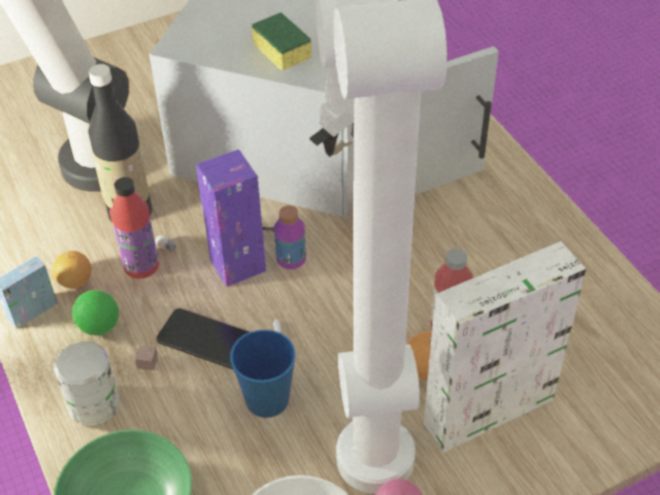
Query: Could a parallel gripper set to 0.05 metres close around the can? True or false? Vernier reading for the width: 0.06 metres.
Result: False
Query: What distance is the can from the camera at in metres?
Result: 1.21
